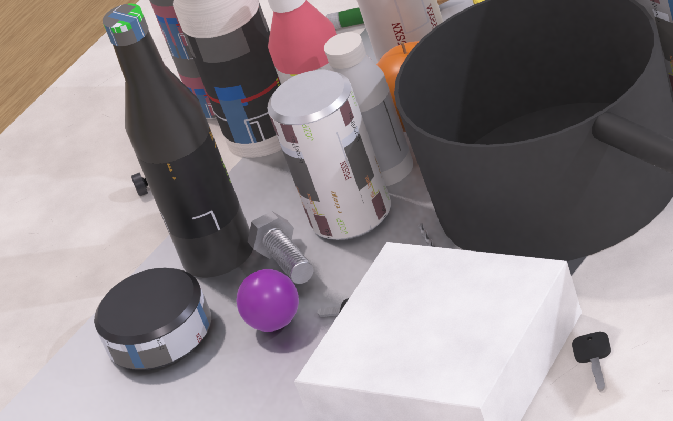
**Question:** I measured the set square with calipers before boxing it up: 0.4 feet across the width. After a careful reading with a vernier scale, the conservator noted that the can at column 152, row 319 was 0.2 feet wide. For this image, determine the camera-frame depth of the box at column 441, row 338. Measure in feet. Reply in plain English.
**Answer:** That's 4 feet.

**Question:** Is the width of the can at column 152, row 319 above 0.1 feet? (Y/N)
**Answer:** Y.

